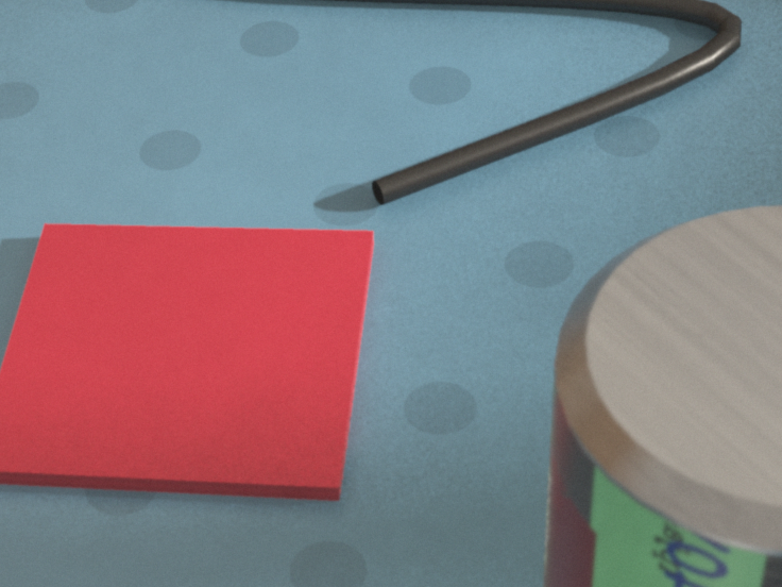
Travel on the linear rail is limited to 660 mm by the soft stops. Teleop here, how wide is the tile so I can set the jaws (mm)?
approximately 82 millimeters
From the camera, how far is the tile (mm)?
approximately 439 millimeters
